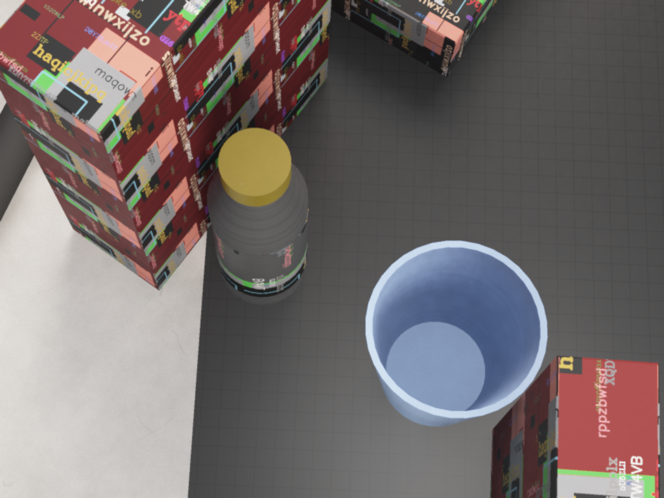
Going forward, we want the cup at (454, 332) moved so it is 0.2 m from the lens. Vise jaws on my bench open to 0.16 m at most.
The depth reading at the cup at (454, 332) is 0.66 m.
